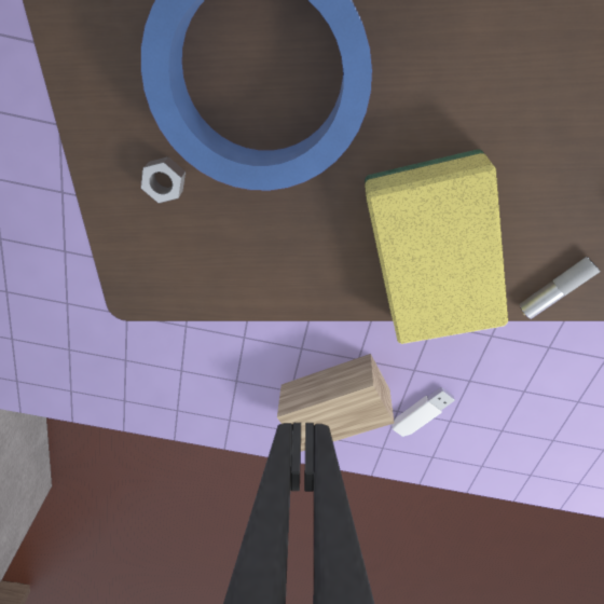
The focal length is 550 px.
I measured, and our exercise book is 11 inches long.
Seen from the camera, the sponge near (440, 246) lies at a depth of 10.6 inches.
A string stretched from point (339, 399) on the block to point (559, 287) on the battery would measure 5.4 inches.
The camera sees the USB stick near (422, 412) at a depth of 14.1 inches.
